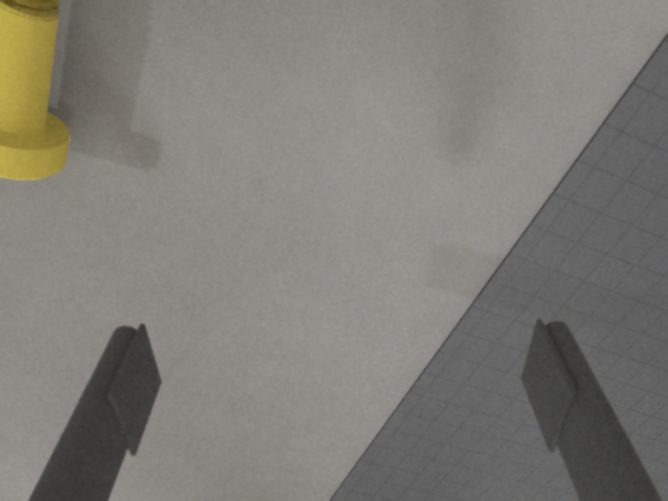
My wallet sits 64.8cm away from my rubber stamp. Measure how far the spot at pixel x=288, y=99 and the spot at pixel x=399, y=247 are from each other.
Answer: Close to 5.6cm.
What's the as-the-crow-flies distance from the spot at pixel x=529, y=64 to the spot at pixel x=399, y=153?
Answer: My estimate is 3.9cm.
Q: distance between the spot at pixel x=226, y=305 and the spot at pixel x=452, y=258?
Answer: Just about 7.5cm.
